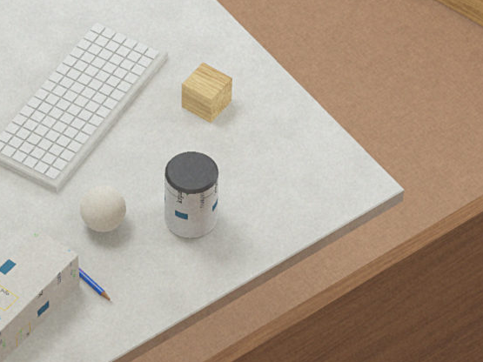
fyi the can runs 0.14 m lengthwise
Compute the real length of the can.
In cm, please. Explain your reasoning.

Real size: about 14.0 cm (your figure)
So the length is 14.0 cm.
